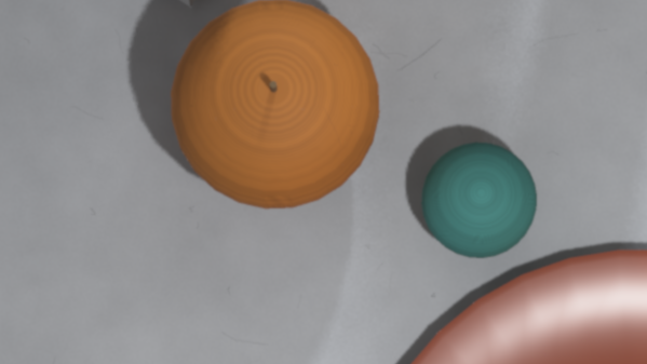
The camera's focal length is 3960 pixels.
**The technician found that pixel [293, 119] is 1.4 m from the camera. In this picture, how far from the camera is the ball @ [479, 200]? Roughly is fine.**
1.4 m

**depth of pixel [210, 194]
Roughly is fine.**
1.5 m

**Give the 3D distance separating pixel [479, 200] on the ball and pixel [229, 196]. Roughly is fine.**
0.1 m

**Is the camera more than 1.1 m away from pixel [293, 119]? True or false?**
true

